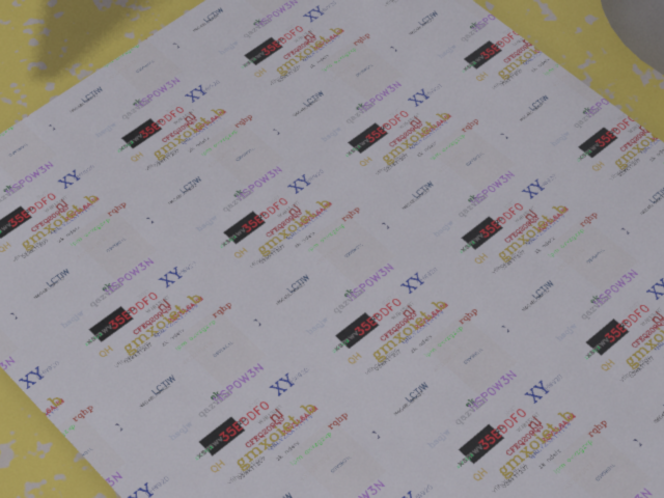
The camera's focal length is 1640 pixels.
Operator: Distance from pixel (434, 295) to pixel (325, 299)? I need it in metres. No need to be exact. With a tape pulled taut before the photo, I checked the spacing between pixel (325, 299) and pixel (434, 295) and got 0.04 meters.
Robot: 0.04 meters
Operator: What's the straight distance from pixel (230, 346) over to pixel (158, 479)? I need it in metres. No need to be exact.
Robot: 0.06 meters
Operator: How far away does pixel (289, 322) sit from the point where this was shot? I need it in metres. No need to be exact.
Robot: 0.6 meters
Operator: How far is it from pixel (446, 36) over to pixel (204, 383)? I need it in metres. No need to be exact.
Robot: 0.19 meters
